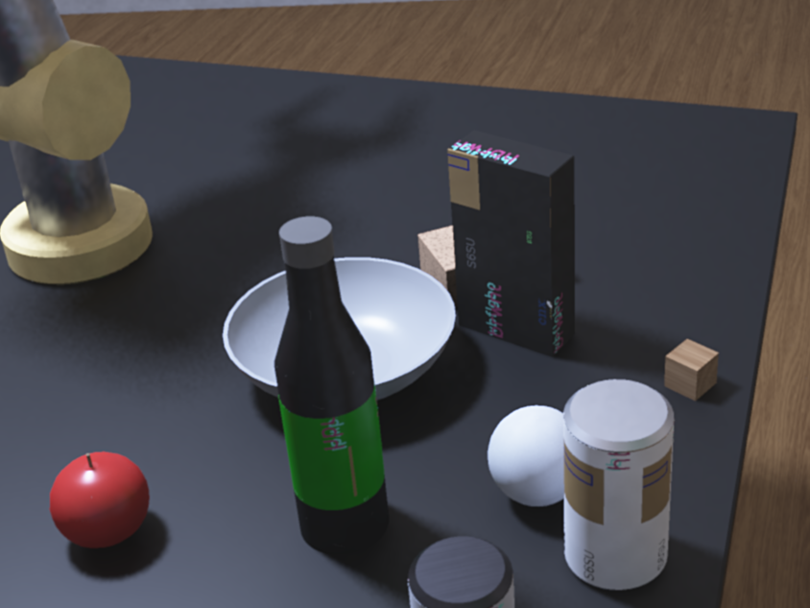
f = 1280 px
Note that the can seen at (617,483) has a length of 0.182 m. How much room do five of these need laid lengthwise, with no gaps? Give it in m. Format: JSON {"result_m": 0.91}
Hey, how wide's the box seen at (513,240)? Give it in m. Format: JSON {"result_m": 0.132}
